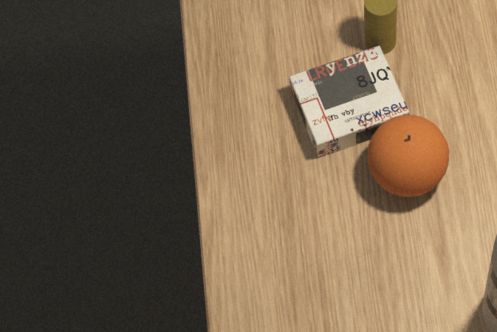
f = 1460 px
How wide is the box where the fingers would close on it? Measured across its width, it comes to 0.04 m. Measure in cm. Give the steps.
True size ≈ 4.0 cm (given)
Answer: 4.0 cm
